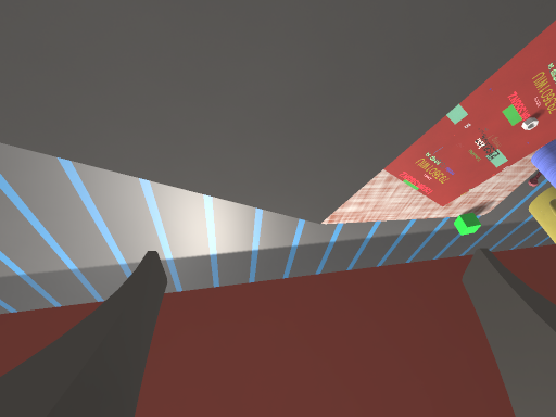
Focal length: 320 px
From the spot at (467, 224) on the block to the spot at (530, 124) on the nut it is 18 cm.
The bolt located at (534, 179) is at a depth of 40 cm.
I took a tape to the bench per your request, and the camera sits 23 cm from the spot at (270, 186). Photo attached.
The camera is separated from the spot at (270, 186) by 23 cm.
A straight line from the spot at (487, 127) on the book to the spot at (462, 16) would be 19 cm long.
